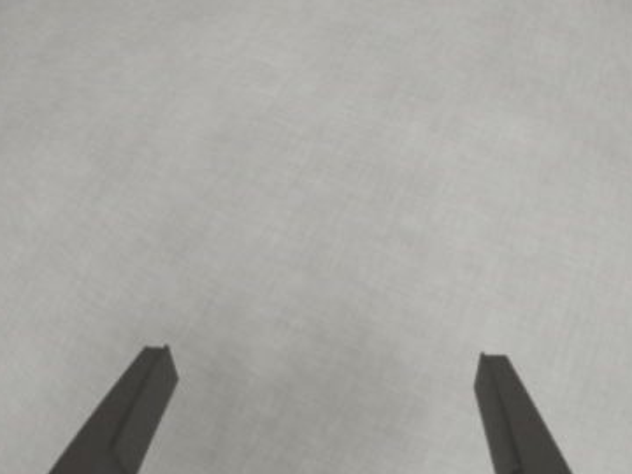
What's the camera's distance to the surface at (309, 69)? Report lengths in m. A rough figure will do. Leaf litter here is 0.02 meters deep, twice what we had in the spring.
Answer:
0.22
